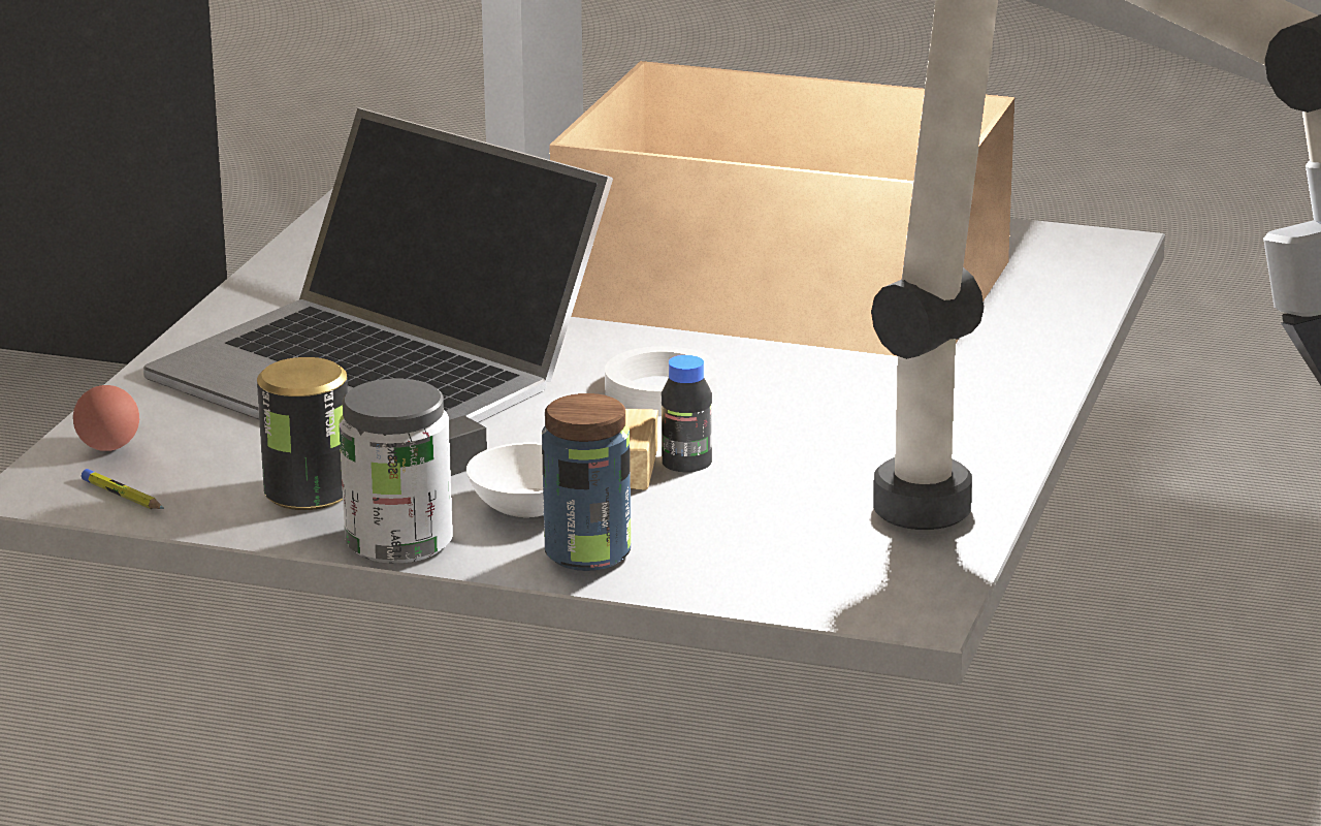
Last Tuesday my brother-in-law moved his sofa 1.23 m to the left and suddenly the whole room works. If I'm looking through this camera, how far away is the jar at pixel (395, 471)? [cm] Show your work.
Real span ≈ 14.7 cm
Opposite edges: (391, 379), (398, 561)
Span in the image = √((398 - 391)² + (561 - 379)²) = 182 px
Focal length ≈ 3290 px
Depth = focal length × real span / span in the image = 3290 × 14.7 / 182 = 265.7 cm
